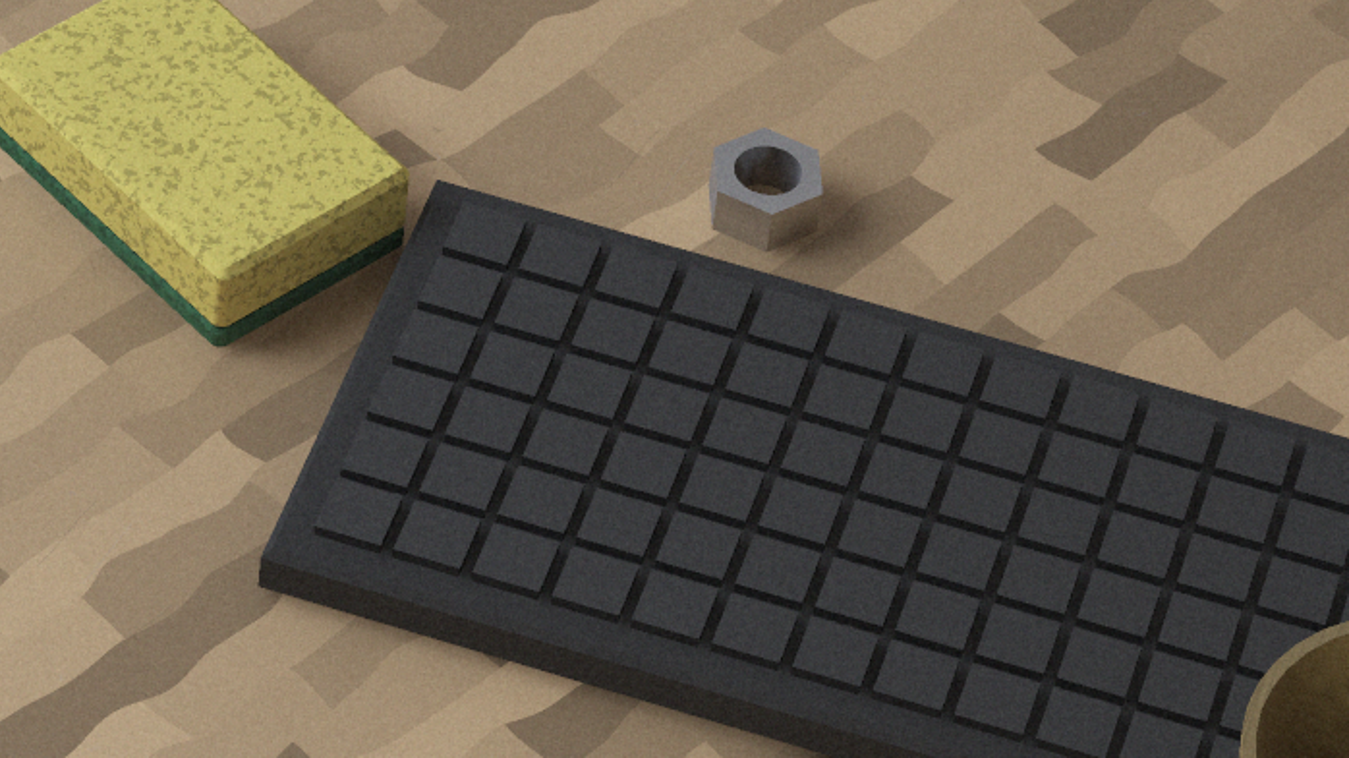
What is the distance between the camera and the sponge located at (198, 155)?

1.56 m.

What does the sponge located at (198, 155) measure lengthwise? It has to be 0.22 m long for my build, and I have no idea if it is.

0.09 m.

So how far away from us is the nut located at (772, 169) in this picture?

1.59 m.

